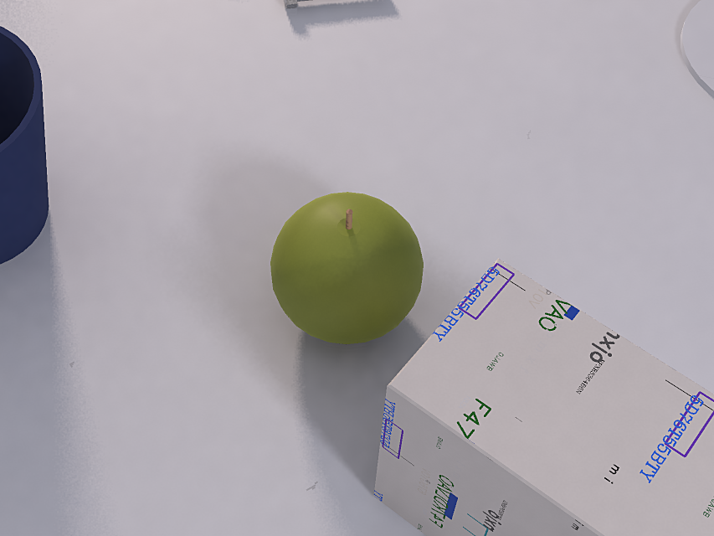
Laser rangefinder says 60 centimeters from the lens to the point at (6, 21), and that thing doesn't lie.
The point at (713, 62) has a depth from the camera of 59.4 centimeters.
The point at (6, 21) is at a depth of 60 centimeters.
